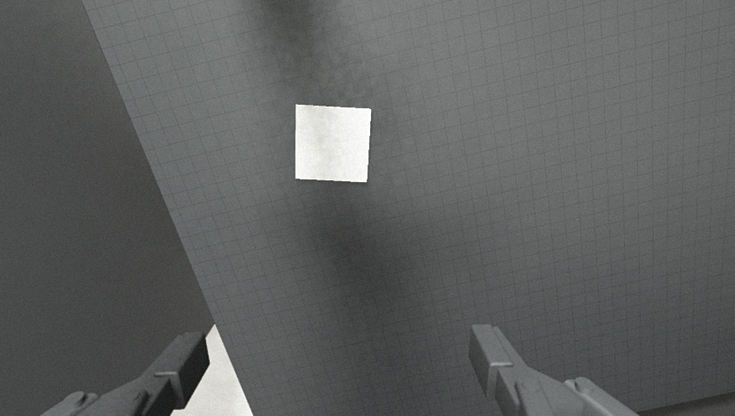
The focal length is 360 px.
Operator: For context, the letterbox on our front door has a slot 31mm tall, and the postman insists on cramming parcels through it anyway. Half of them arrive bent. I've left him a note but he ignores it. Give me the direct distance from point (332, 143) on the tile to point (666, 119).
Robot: 361mm
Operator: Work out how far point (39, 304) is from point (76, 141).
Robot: 318mm
